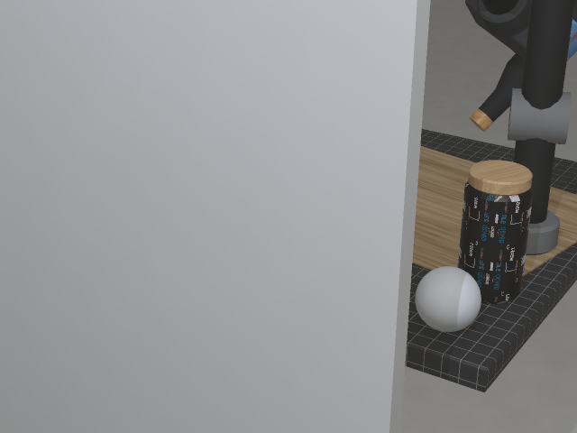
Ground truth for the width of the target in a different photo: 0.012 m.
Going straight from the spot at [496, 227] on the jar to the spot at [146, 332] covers 0.39 m.
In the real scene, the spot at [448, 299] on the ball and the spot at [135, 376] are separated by 0.317 m, point to point.
